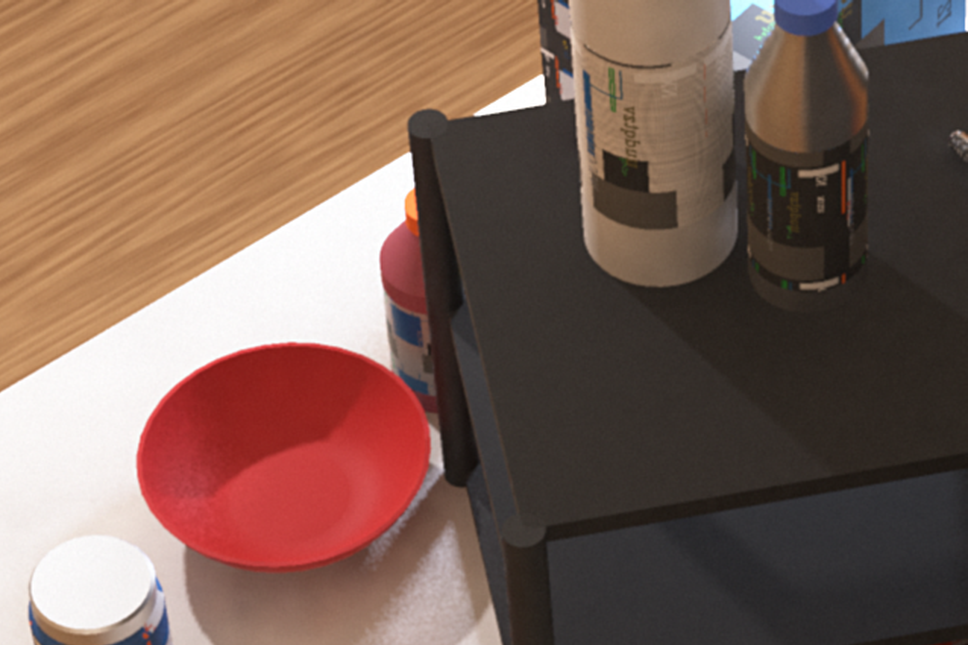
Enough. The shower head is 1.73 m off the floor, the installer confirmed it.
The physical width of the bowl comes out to 0.16 m.
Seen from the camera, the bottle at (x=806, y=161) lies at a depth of 2.18 m.
